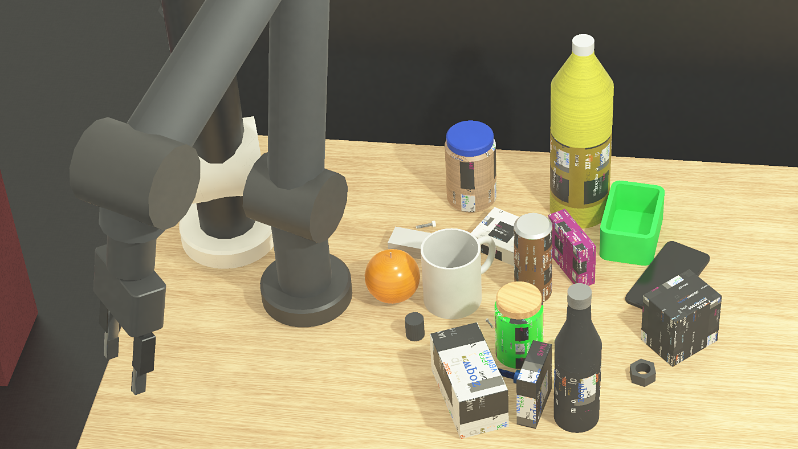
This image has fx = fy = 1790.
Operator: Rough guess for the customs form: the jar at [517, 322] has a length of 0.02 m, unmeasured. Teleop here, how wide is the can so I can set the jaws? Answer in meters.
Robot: 0.05 m.
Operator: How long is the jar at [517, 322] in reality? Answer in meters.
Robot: 0.12 m.
